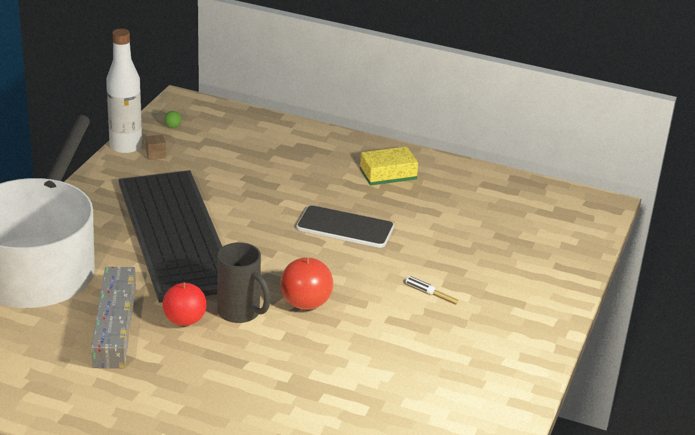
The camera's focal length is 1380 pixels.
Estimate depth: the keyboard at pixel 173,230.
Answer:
232 centimetres
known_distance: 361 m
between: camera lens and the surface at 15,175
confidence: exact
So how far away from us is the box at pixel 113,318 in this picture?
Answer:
208 centimetres
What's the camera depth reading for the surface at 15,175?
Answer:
That 361 m doesn't fit this picture. I'd estimate 361 centimetres.
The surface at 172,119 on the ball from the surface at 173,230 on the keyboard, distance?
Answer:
36 centimetres
